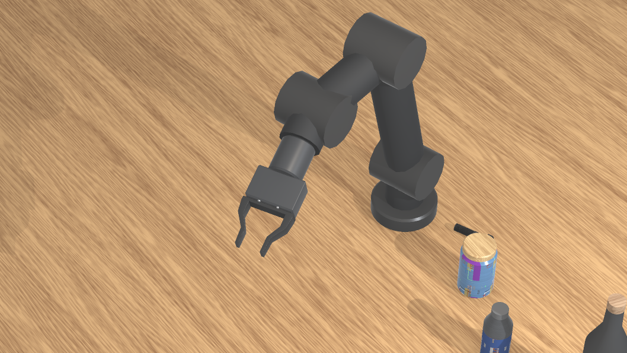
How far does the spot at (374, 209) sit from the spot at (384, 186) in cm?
6 cm
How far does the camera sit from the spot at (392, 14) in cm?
362 cm
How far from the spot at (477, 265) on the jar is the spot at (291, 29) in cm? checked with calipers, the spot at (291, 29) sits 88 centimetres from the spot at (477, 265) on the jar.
88 cm
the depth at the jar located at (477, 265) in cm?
312 cm
